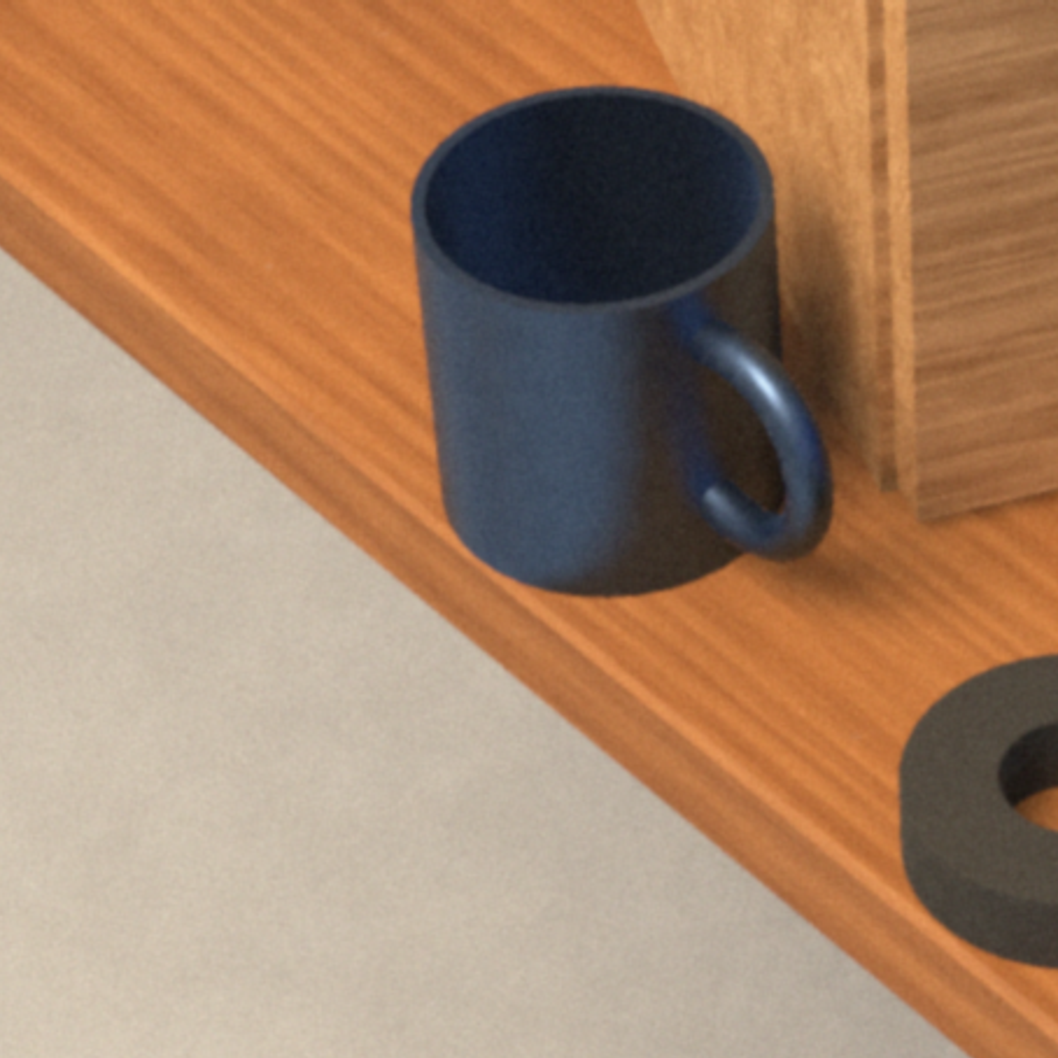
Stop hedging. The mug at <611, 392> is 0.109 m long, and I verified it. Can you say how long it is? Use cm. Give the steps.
Physical size = 10.9 cm (your figure)
There's nothing to calculate: the length is 10.9 cm.
